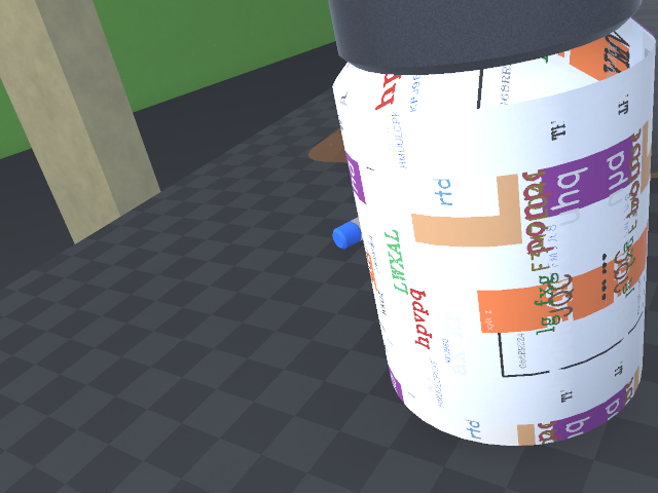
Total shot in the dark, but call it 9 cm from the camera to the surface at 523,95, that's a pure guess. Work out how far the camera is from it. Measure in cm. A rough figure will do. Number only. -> 10
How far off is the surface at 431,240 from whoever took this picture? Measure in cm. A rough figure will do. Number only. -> 12
